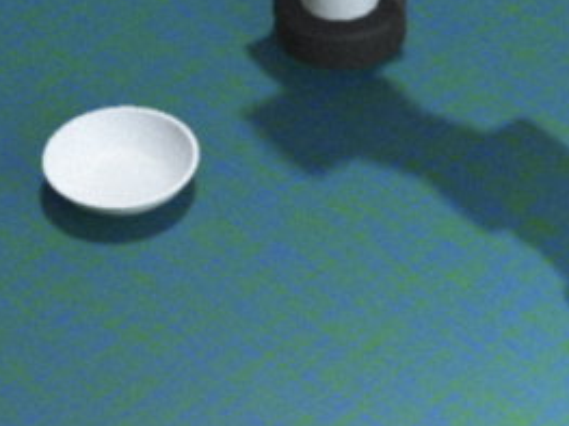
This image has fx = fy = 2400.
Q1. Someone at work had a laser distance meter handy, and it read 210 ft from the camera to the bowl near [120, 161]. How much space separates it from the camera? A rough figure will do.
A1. 210 ft can't be right. It looks like about 6 ft.

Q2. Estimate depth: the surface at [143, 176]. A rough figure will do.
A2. 6 ft.

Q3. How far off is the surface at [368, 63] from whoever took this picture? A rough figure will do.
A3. 6 ft.

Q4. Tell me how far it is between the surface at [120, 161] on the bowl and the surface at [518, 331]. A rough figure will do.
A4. 1 ft.

